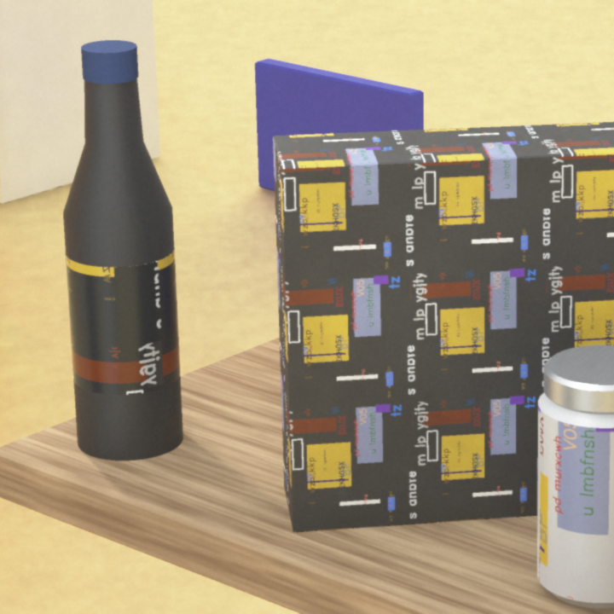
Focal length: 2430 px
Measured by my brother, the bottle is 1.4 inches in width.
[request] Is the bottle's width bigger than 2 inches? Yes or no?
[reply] No.
